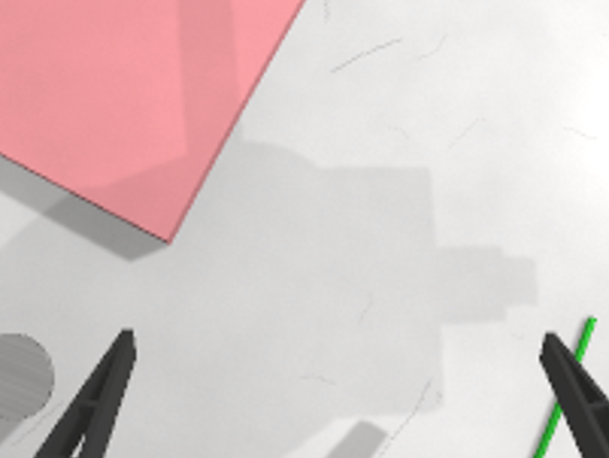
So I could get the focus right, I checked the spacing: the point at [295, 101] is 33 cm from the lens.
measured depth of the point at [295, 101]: 33 cm.
